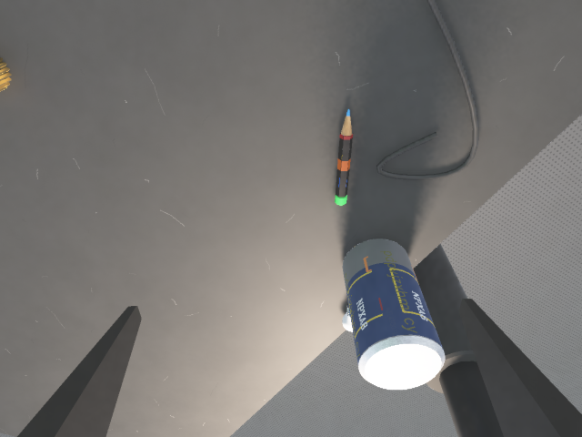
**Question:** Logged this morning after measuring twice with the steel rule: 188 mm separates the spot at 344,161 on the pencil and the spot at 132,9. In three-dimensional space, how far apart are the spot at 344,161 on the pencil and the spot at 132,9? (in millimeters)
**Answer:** 188

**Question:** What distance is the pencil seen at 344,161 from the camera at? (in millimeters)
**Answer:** 326

